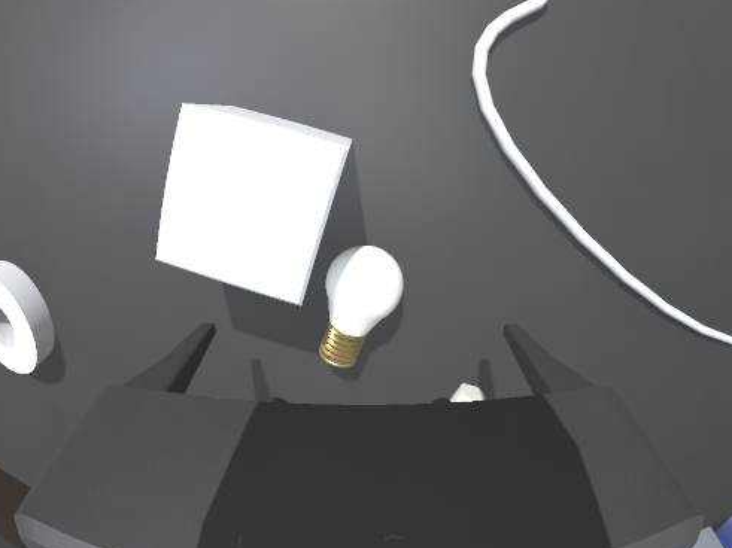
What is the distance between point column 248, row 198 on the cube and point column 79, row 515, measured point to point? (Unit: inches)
3.4 inches

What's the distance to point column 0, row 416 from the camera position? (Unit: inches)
8.4 inches

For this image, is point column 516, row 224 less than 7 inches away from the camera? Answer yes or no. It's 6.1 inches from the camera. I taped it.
Yes

